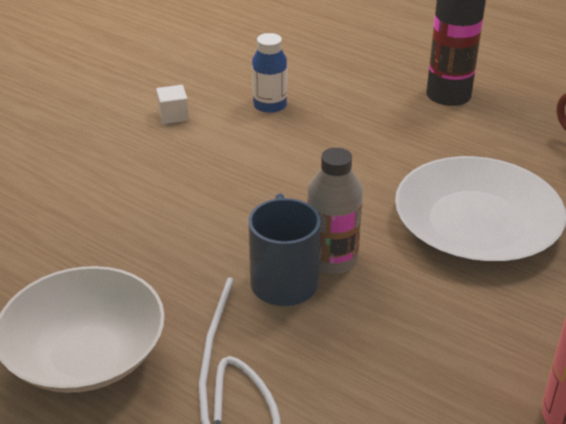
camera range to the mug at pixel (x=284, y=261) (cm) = 86.4
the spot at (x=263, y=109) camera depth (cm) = 117.5
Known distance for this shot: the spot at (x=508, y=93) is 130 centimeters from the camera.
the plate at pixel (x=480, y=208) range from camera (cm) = 108.6
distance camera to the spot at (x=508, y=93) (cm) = 130
